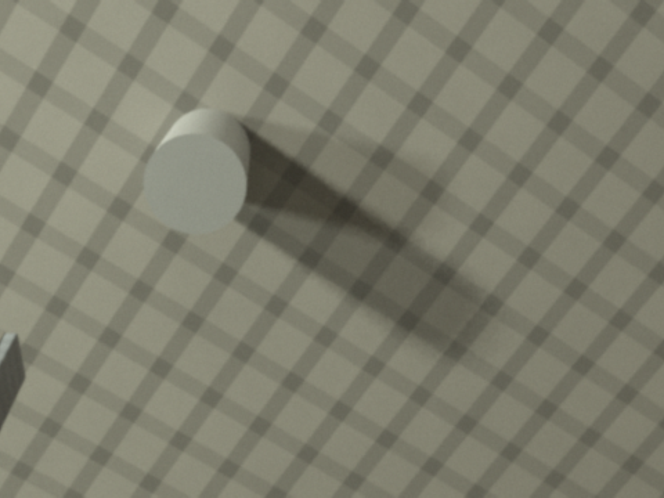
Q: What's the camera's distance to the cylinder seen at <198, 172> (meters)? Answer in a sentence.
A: Its depth is about 0.24 m.
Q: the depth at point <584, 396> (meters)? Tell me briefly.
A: Somewhere near 0.334 m.
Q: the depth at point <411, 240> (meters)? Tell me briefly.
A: Roughly 0.31 m from the viewpoint.
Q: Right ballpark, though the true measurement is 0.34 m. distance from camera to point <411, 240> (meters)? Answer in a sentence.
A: It's 0.34 m away.
